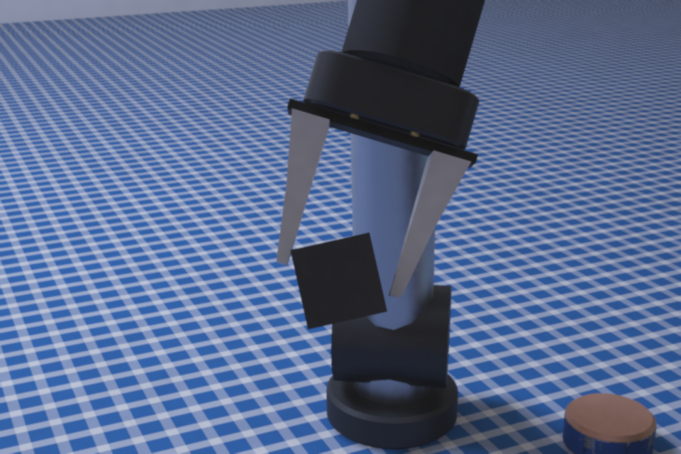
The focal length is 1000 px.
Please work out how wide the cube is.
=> The cube measures 43 millimeters across.
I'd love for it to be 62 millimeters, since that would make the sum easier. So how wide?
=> The span of the cube from edge to edge is 43 millimeters.
